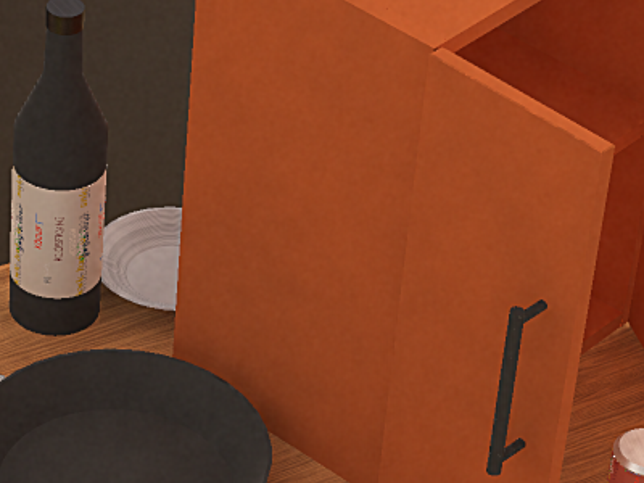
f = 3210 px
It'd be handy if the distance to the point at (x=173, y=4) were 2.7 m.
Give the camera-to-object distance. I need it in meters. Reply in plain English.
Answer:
The camera sees the point at (x=173, y=4) at a depth of 3.03 m.
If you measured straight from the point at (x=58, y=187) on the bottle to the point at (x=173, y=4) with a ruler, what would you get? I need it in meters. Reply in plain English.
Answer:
Between the point at (x=58, y=187) on the bottle and the point at (x=173, y=4), the distance is 0.5 m.
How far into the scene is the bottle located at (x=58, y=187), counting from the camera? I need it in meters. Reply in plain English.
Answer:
Measured from the camera, the bottle located at (x=58, y=187) is 2.56 m away.
